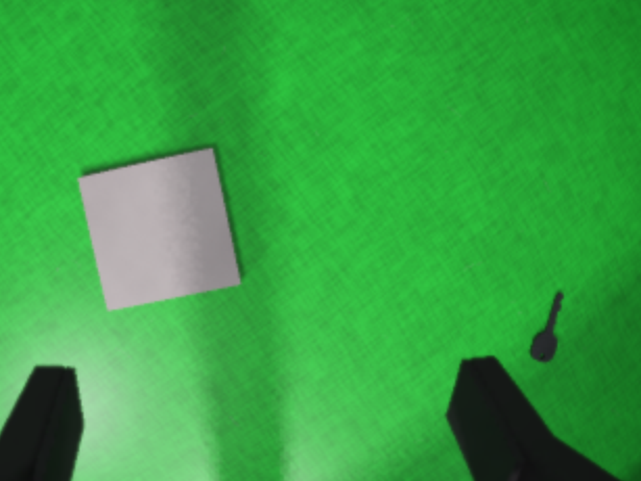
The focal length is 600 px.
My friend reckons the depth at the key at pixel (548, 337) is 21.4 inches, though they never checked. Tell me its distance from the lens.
Roughly 14.7 inches.

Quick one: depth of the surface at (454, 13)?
Roughly 13.7 inches.

